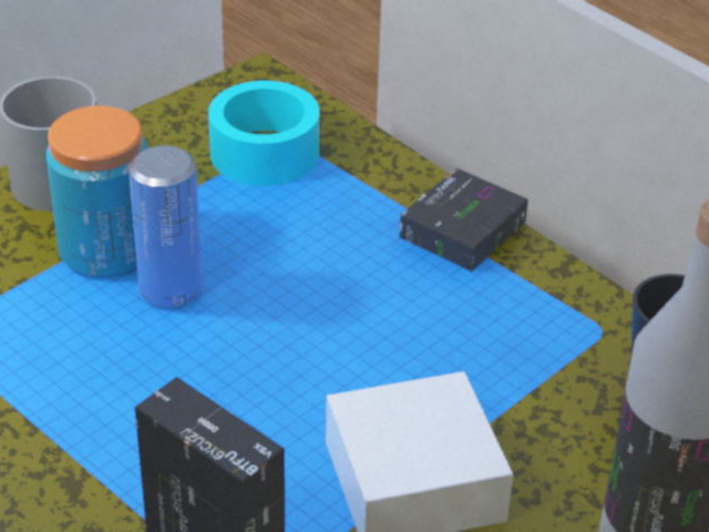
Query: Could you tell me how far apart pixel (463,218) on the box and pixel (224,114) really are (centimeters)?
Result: 25.5 centimeters
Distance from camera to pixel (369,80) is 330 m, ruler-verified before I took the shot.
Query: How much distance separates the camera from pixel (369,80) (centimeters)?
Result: 330 m can't be right. It looks like about 327.3 centimeters.
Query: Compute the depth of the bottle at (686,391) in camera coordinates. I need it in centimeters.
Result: 96 centimeters
